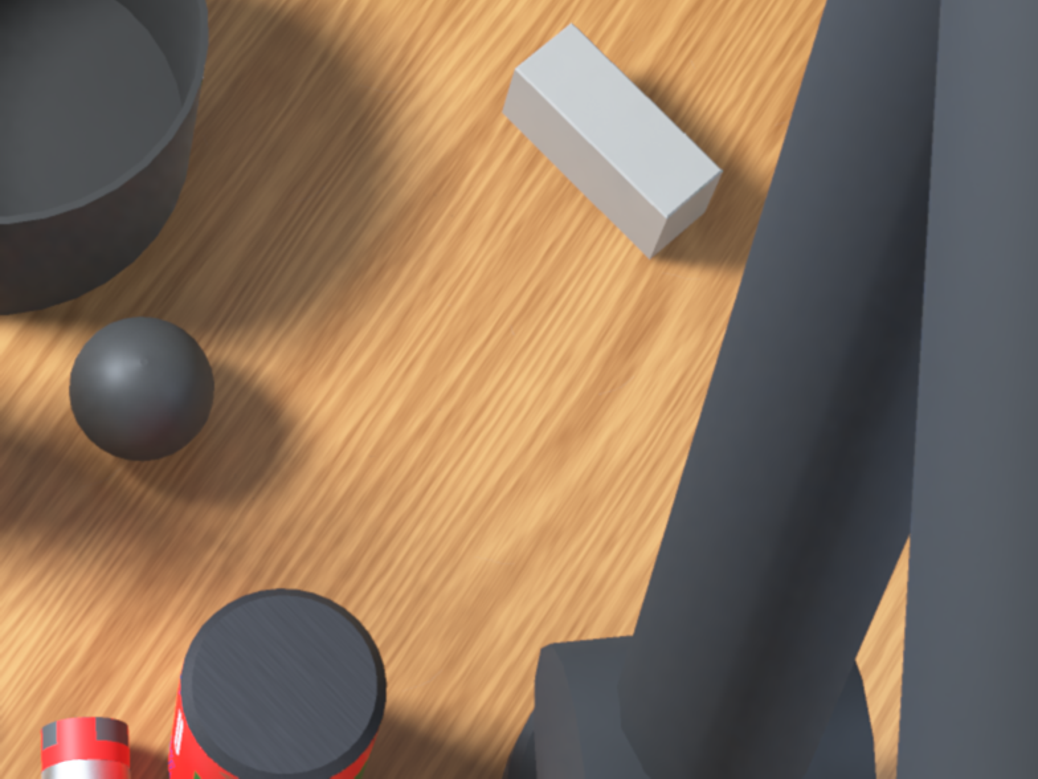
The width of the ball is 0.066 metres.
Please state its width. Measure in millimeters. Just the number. 66
